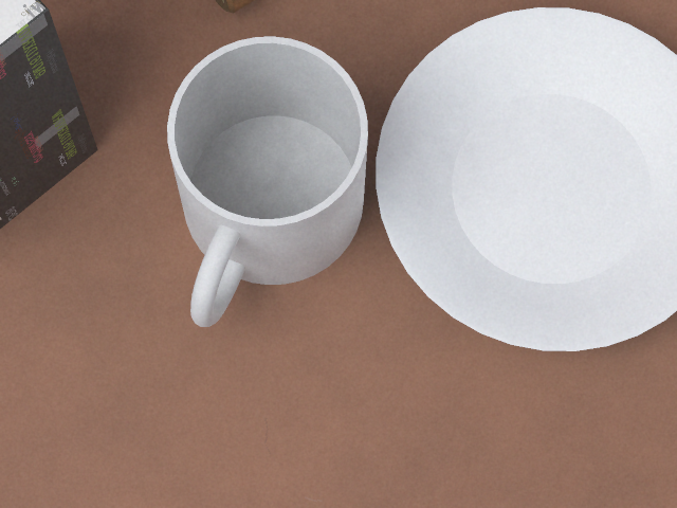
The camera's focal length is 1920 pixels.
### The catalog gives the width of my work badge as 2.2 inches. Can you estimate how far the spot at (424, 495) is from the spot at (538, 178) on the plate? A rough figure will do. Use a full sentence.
The 3D distance between the spot at (538, 178) on the plate and the spot at (424, 495) comes to 6 inches.

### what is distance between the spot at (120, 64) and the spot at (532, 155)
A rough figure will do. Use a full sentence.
A string stretched from the spot at (120, 64) to the spot at (532, 155) would measure 8 inches.

